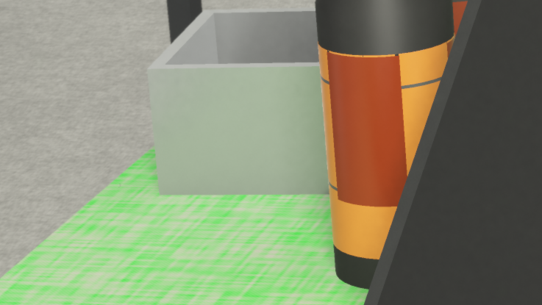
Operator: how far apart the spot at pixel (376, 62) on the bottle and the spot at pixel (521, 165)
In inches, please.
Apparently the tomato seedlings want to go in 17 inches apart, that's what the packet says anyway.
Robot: 5.4 inches
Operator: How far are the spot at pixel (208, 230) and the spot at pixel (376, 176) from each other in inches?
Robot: 5.5 inches
